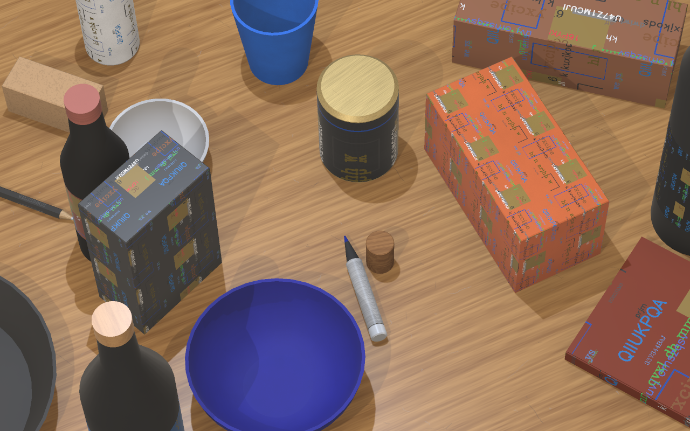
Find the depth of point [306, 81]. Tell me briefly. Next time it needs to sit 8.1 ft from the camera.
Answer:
About 6.8 ft from the camera.
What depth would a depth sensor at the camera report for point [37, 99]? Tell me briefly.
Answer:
About 6.6 ft from the camera.
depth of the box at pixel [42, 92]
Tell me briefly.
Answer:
The camera is 6.6 ft from the box at pixel [42, 92].
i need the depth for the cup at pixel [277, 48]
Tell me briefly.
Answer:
It's 6.6 ft away.
